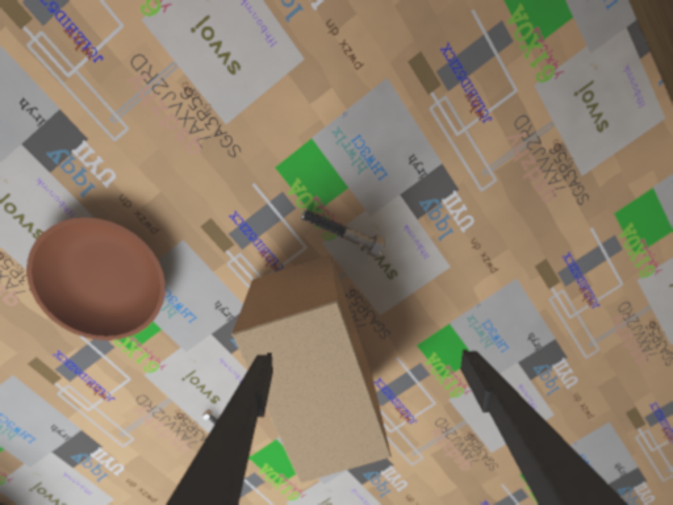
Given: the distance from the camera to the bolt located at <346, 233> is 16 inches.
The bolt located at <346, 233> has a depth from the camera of 16 inches.
